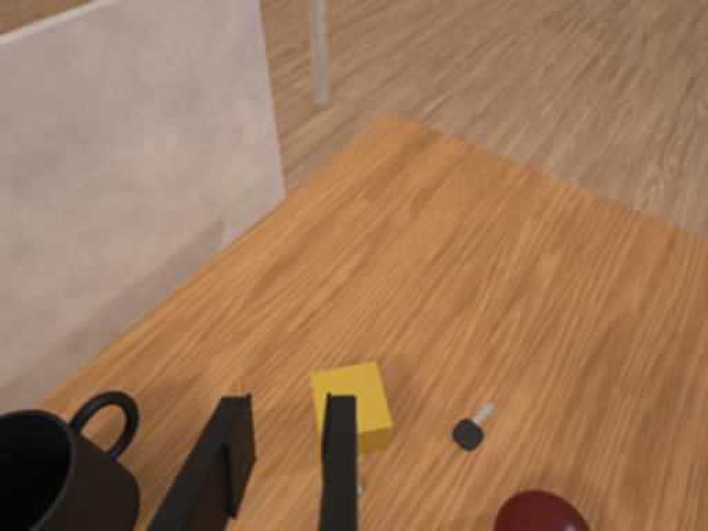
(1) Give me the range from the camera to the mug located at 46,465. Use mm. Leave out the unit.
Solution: 331
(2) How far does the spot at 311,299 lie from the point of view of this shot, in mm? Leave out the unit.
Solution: 464
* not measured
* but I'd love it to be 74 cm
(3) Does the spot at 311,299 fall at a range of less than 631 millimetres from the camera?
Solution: Yes
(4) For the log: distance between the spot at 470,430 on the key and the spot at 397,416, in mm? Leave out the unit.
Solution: 62
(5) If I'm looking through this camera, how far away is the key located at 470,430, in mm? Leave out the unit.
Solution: 378
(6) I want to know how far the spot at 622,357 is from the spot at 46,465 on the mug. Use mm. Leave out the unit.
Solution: 494
